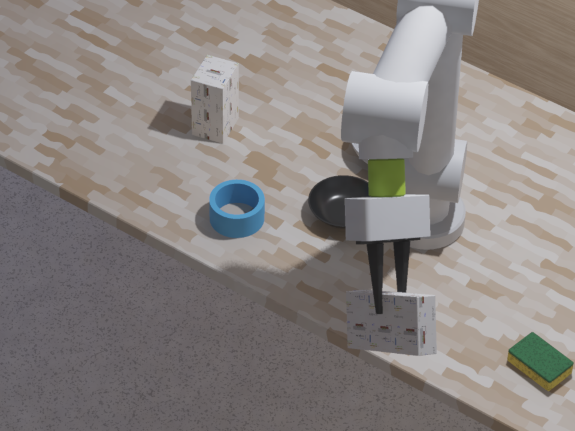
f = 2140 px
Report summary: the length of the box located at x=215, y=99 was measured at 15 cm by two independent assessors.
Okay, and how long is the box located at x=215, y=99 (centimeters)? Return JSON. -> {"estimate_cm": 15}
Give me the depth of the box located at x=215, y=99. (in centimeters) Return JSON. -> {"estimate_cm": 369}
